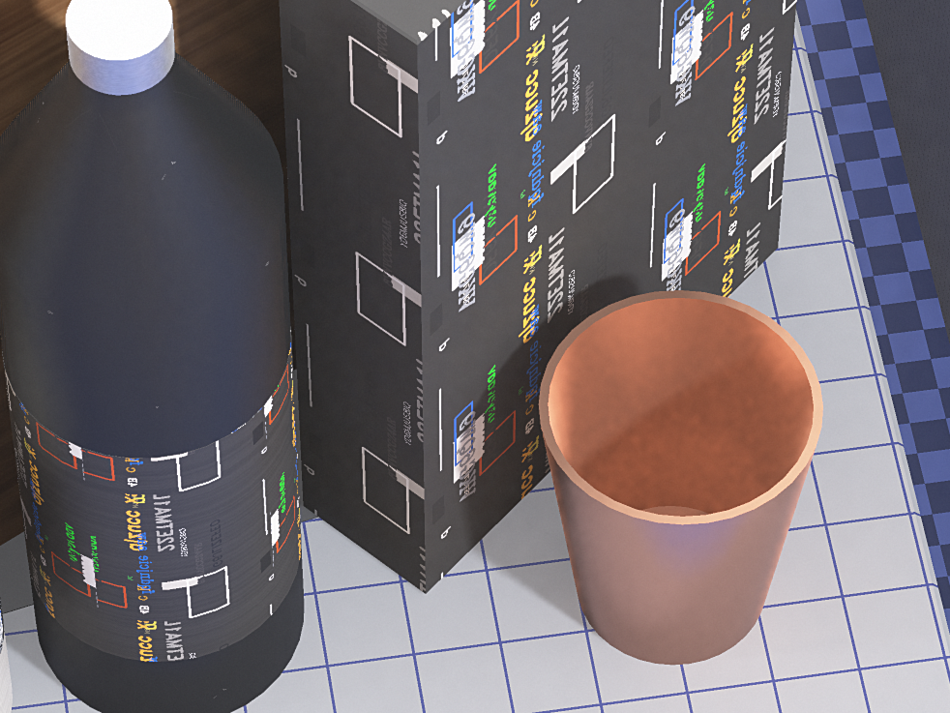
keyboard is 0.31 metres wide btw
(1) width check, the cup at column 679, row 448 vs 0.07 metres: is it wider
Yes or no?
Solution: yes
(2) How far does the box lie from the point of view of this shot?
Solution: 1.64 metres
